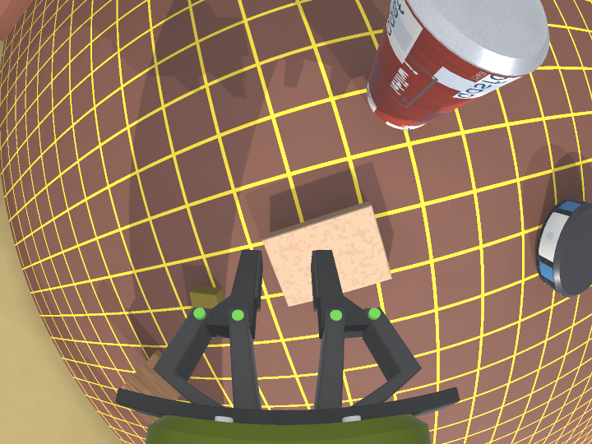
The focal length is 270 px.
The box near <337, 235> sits 17.8cm from the camera.
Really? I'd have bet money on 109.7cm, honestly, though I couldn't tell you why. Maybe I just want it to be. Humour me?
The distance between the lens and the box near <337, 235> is 17.8cm.
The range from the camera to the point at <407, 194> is 18.6cm.
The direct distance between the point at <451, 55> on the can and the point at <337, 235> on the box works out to 13.5cm.
